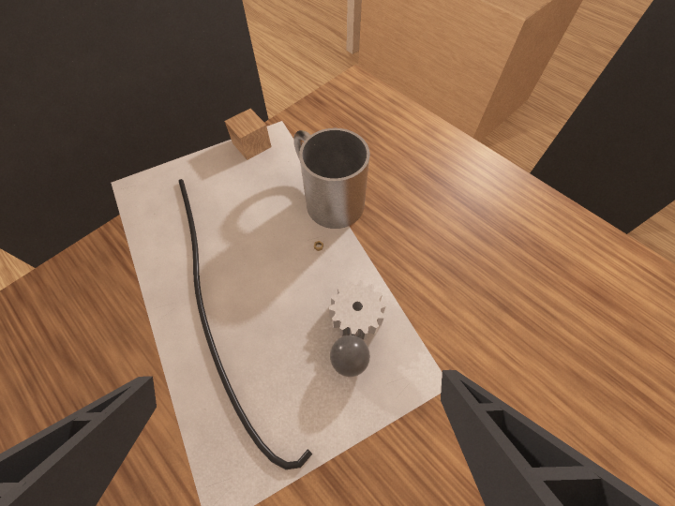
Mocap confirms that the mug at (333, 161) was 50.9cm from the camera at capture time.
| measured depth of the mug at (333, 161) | 50.9cm |
